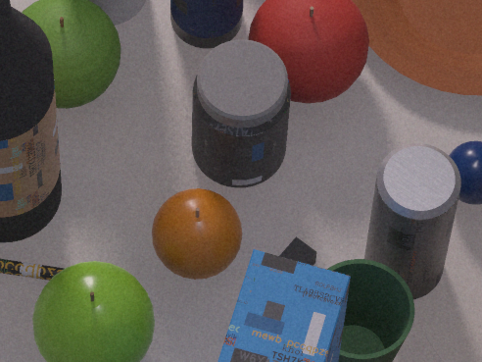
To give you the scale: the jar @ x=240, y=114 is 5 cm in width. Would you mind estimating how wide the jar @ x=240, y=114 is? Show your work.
True span: about 5.0 cm, as given
Answer: 5.0 cm
